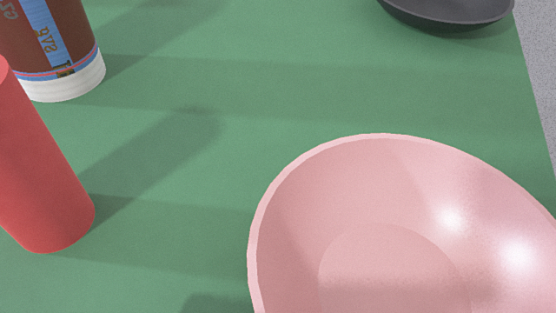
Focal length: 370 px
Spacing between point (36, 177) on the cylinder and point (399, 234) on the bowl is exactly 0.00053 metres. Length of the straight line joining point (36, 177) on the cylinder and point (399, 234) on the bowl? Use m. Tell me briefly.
That 0.00053 metres doesn't fit this picture. I'd estimate 0.142 metres.
